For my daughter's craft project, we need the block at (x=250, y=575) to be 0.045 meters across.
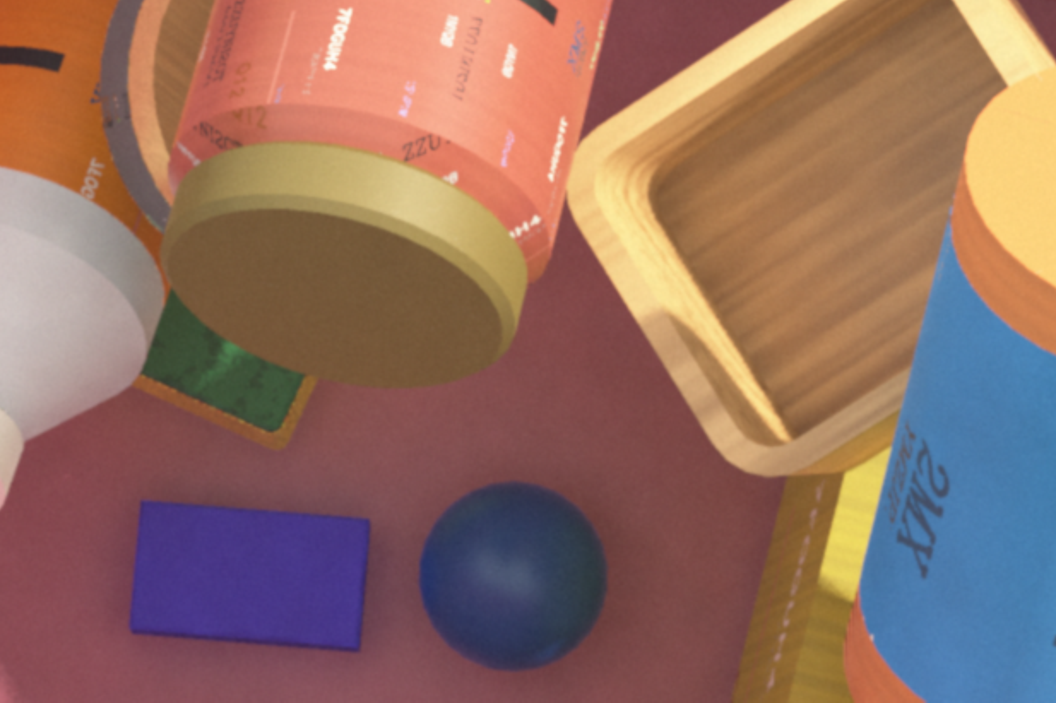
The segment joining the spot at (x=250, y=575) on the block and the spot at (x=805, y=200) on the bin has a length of 0.17 meters.
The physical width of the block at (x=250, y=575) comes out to 0.03 meters.
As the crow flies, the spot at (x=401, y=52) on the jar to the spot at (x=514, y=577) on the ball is 0.212 meters.
